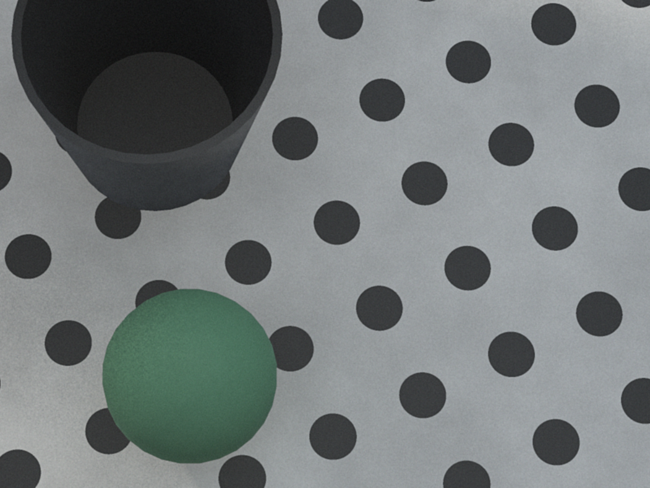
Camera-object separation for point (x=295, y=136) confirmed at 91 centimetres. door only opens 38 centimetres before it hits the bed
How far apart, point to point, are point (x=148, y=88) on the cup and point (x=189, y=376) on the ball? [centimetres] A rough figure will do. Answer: 12
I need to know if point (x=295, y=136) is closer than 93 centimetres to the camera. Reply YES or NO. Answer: YES
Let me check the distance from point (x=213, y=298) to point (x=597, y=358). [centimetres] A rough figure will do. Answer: 13
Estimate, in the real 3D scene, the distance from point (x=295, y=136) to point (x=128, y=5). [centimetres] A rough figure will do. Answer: 7
